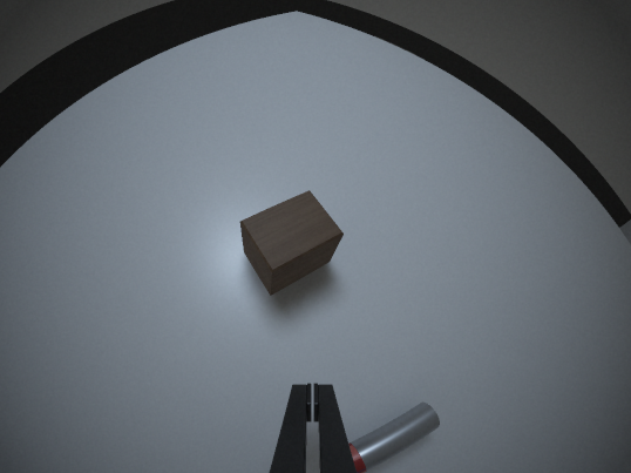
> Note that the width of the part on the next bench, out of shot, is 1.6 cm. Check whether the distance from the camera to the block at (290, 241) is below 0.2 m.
Yes
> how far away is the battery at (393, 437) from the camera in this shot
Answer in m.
0.119
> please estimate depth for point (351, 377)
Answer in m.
0.153
